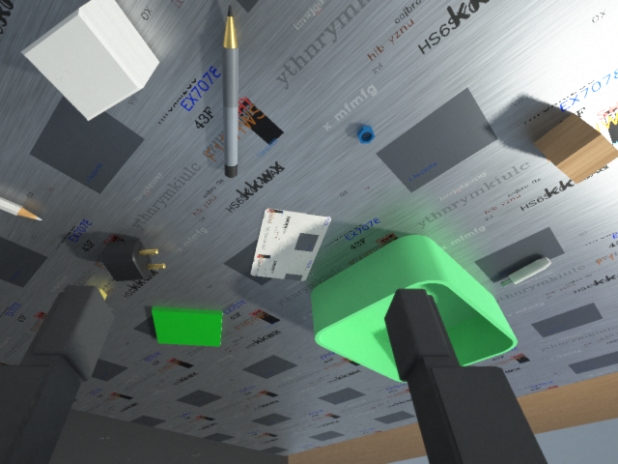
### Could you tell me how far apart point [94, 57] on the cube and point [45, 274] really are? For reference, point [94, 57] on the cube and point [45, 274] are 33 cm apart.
33 cm

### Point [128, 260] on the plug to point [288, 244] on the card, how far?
approx. 17.6 cm

